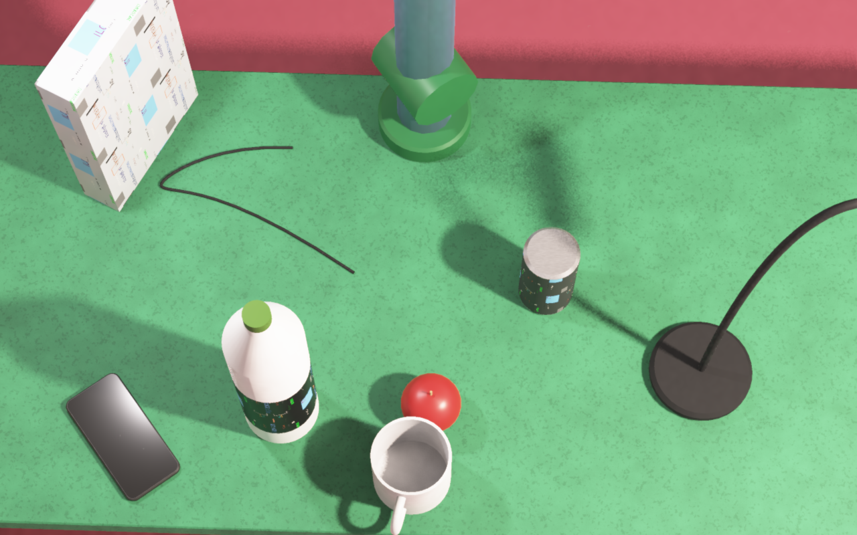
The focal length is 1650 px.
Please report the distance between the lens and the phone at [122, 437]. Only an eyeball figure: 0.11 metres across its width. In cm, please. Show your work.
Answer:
Actual size ≈ 7.1 cm
Edge pixels: (97, 454), (149, 419)
Size in pixels = sqrt((149 - 97)^2 + (454 - 419)^2) = 63 px
Depth = focal length * actual size / size in pixels = 1650 * 7.1 / 63 = 186.0 cm
